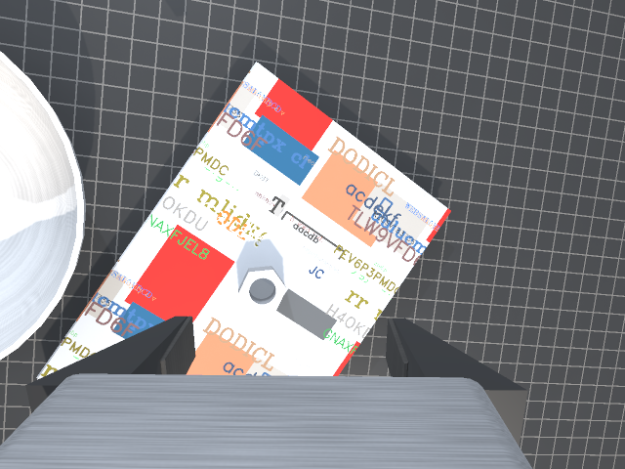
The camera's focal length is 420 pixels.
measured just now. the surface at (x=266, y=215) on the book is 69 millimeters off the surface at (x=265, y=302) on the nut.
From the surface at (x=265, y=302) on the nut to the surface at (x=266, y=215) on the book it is 69 millimeters.
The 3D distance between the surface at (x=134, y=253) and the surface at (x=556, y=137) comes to 386 millimeters.
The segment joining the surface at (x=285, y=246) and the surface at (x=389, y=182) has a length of 102 millimeters.
